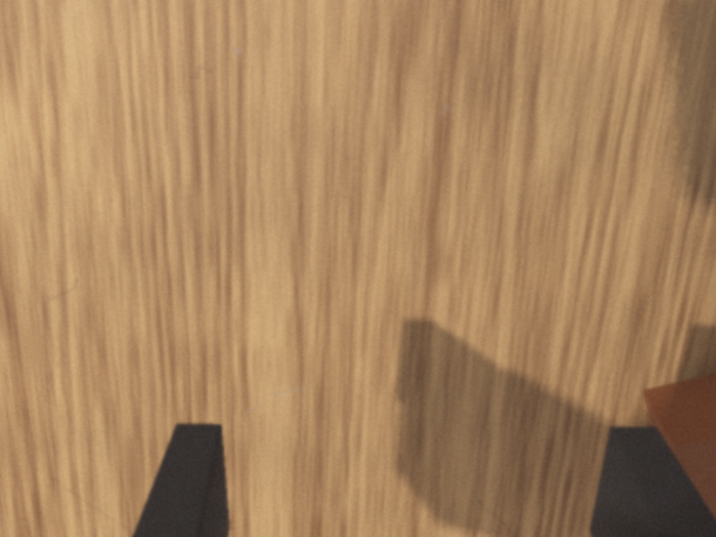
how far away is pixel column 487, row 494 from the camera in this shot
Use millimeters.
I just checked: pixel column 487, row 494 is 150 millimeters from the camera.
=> 150 millimeters
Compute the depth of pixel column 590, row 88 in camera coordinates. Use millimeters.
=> 118 millimeters
